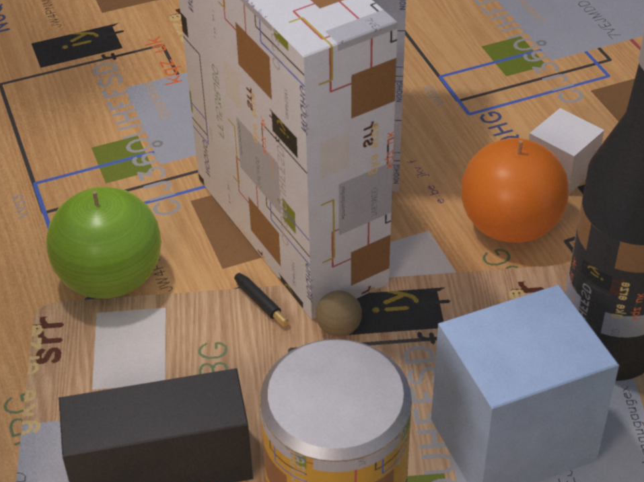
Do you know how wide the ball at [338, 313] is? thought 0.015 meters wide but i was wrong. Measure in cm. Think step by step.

Depth ≈ 75.9 cm
Edge pixels: (322, 297), (355, 329)
Span in the image = √((355 - 322)² + (329 - 297)²) = 46 px
Focal length ≈ 1250 px
Physical span = depth · span in the image / focal length = 75.9 · 46 / 1250 = 2.8 cm
